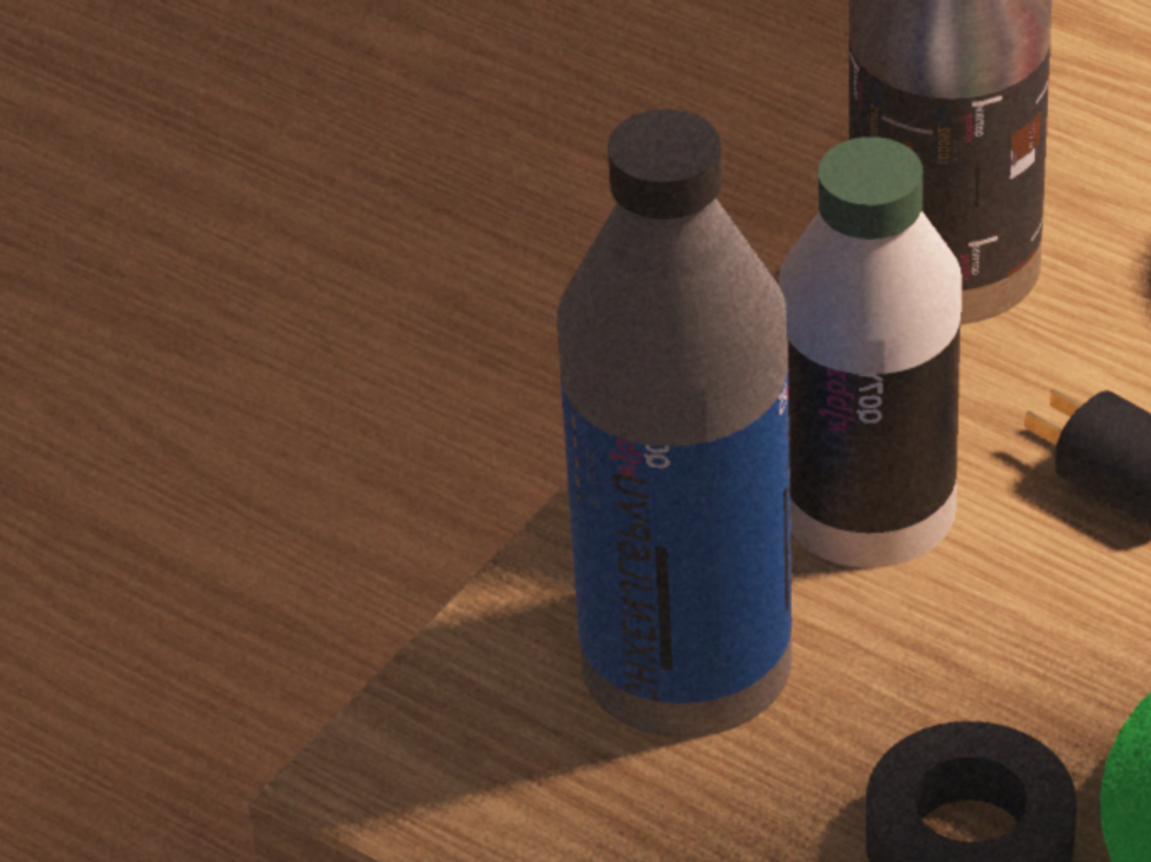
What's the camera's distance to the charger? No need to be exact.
126 cm

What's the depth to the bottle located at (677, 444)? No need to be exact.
113 cm

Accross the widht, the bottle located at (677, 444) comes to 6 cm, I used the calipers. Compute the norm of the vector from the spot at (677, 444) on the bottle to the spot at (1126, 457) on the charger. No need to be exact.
18 cm

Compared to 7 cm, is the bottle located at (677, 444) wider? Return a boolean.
false

